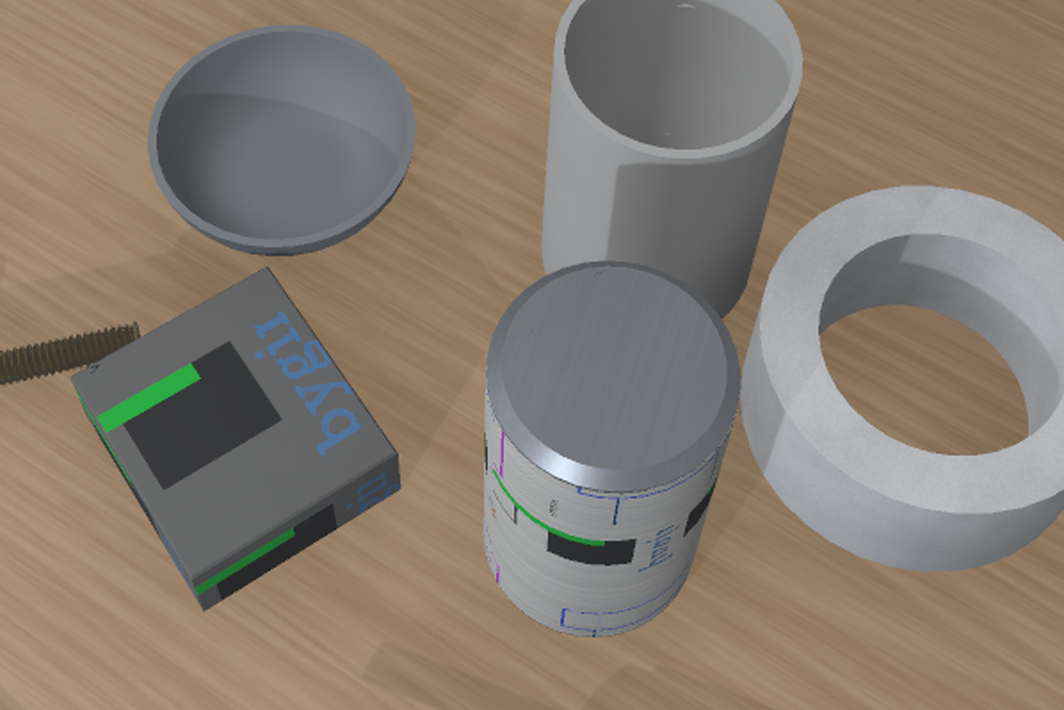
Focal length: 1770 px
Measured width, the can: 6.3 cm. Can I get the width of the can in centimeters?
6.3 cm
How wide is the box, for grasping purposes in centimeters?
7.3 cm
